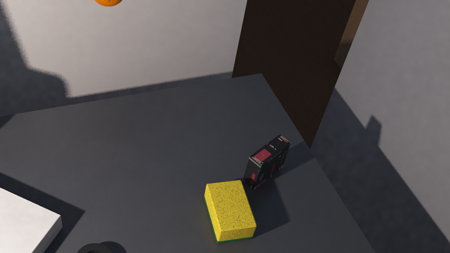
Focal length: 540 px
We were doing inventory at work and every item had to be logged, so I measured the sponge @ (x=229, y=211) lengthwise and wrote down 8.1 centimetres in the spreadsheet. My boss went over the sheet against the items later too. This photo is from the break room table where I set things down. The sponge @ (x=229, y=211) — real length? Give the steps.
Actual size = 8.1 cm (given)
There's nothing to calculate: the length is 8.1 cm.
